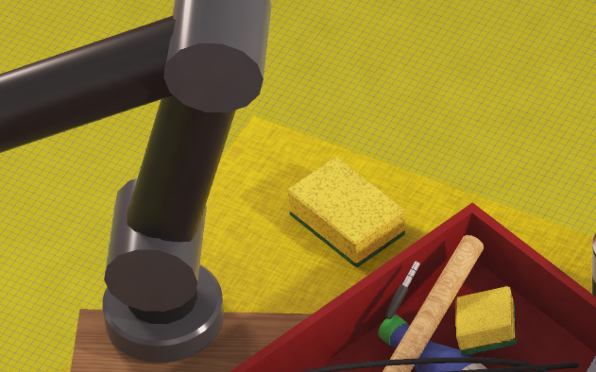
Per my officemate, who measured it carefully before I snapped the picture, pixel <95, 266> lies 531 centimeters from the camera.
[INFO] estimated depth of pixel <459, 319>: 399 centimeters
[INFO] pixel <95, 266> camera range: 531 centimeters
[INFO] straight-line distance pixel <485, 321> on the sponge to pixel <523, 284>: 13 centimeters
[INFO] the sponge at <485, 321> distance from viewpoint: 397 centimeters
